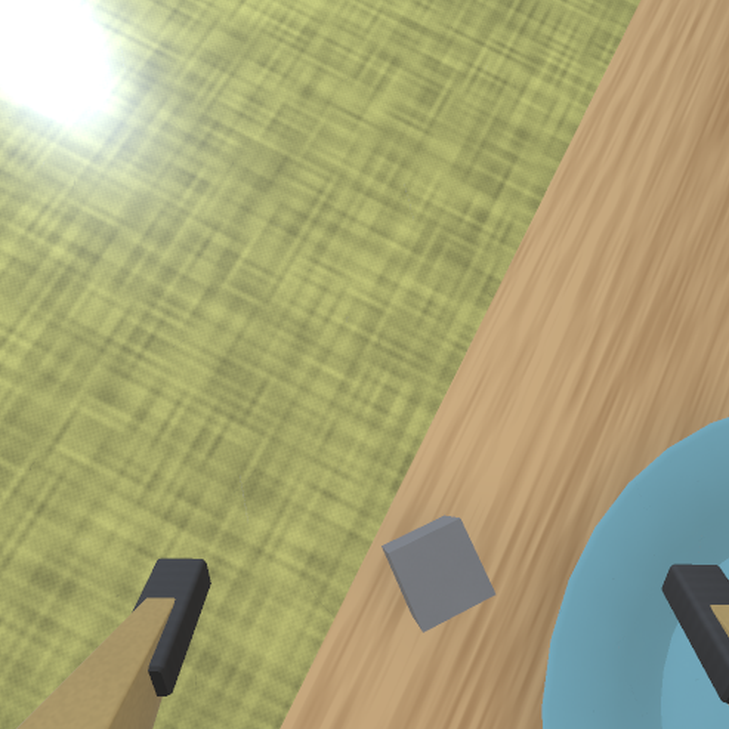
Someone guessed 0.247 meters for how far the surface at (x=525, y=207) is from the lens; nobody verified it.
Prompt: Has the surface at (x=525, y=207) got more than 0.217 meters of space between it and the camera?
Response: Yes.

